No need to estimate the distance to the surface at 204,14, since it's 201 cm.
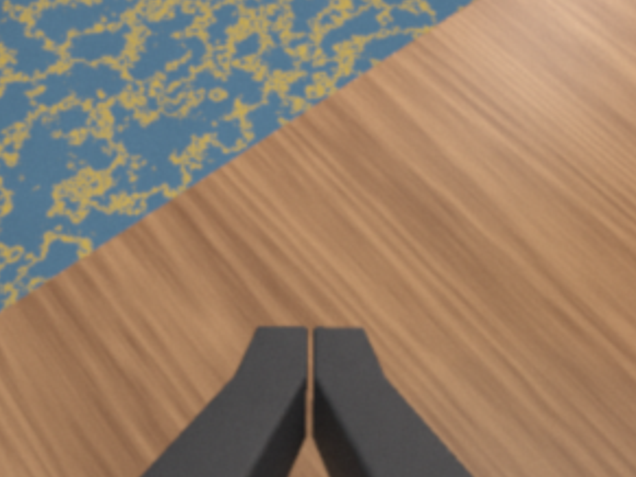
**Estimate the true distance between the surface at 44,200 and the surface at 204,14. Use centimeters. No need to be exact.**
73 cm

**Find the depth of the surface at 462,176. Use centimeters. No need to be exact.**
43 cm

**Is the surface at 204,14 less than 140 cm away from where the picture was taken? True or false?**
False

